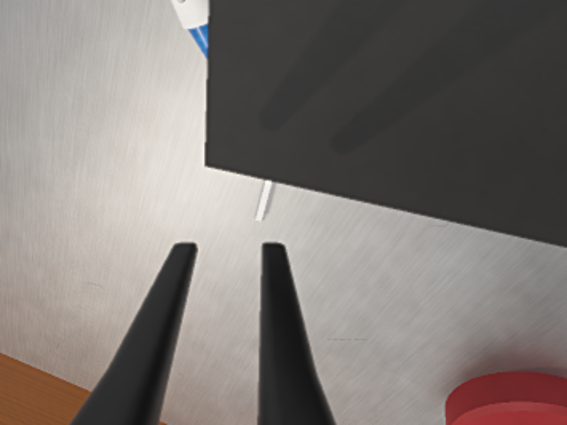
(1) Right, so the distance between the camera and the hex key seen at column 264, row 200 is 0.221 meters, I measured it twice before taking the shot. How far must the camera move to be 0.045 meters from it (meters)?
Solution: 0.176
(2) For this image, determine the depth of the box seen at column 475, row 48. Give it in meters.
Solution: 0.102
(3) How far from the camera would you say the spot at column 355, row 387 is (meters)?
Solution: 0.315
